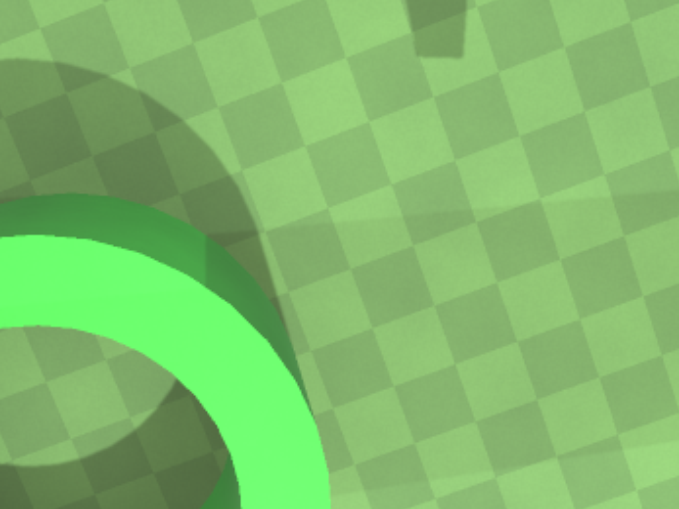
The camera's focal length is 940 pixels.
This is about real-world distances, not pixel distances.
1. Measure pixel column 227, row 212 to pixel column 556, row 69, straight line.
8.1 cm
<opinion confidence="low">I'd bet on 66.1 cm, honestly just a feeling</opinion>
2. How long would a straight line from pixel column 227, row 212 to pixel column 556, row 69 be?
8.1 cm
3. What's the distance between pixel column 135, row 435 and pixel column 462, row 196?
9.6 cm
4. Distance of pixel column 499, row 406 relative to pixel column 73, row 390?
10.2 cm
